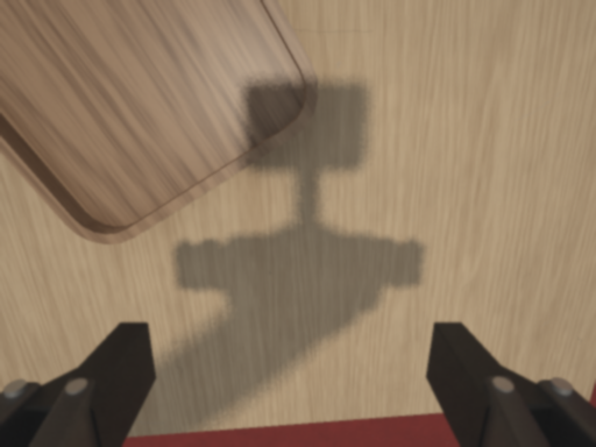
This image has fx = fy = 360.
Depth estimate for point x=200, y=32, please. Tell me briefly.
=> The z-distance from the camera to point x=200, y=32 is 7.5 inches.
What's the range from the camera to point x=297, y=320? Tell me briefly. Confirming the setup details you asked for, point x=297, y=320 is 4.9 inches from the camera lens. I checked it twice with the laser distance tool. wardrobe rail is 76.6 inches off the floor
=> Relative to the camera, point x=297, y=320 sits at a depth of 4.9 inches.
